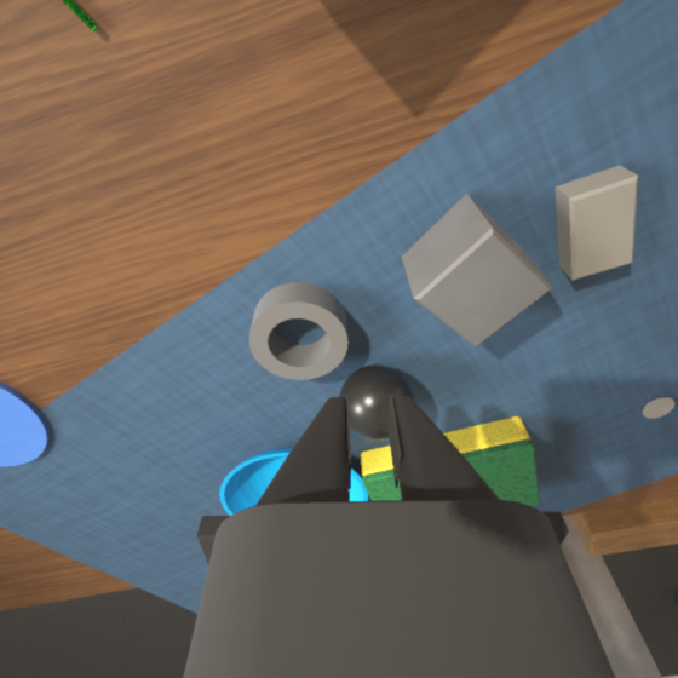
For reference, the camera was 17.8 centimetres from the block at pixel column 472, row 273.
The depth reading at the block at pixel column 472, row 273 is 17.8 centimetres.
